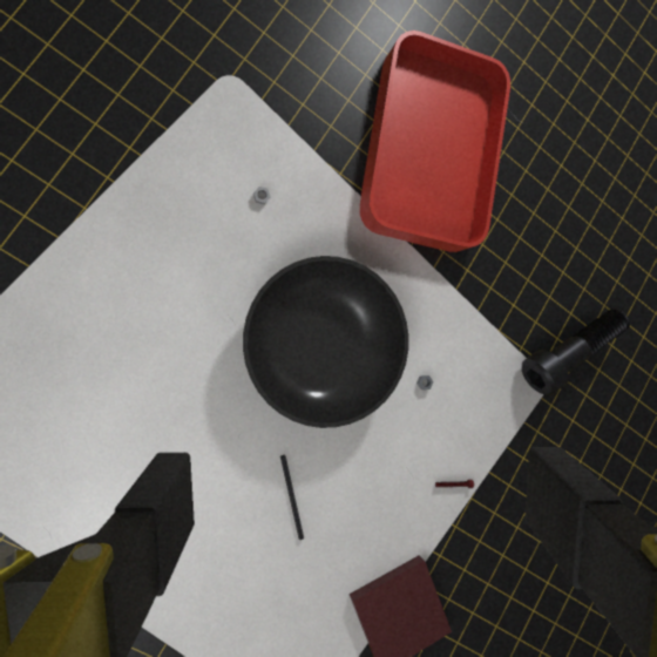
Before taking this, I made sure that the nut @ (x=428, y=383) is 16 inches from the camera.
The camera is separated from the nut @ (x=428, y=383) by 16 inches.
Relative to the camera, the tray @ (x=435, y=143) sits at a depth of 16.2 inches.
